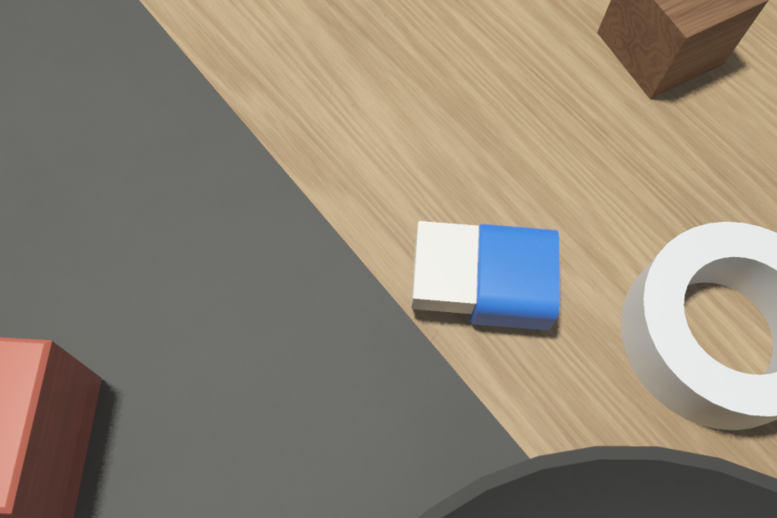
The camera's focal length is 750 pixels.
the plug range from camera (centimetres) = 19.9
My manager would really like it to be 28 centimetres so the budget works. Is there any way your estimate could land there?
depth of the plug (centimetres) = 19.9
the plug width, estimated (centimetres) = 2.7
